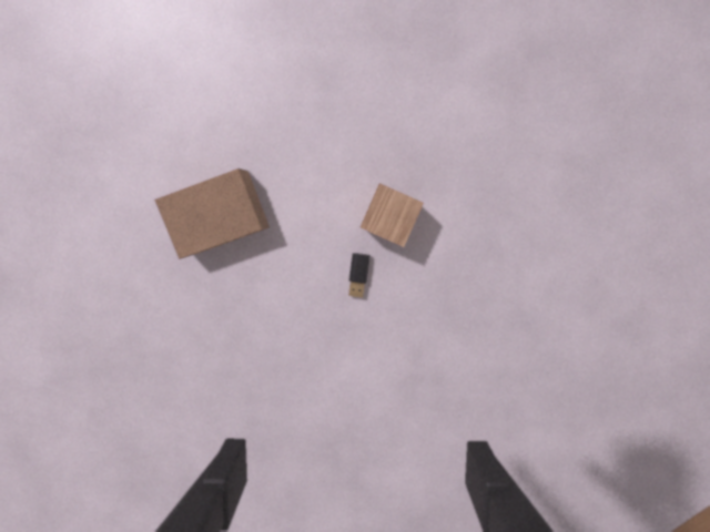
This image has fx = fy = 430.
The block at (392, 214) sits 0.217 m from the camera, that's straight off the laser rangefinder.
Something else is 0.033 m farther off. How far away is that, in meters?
0.25 m
